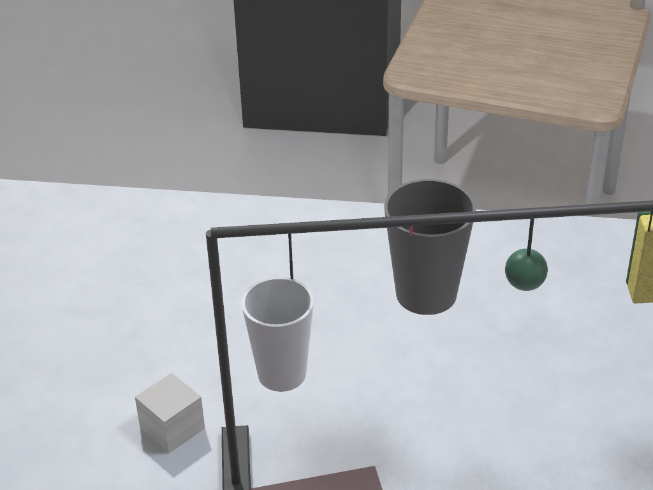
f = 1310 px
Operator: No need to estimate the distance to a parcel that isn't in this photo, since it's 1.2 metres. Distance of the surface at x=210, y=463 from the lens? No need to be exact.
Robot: 1.4 metres
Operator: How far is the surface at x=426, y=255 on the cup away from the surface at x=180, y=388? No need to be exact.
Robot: 0.4 metres
